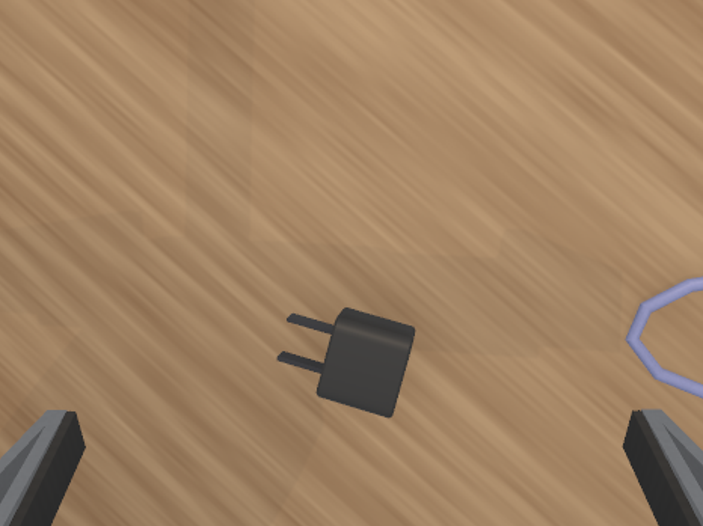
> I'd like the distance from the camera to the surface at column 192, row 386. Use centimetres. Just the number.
22.8
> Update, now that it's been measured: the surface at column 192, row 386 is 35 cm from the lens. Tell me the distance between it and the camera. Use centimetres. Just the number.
35
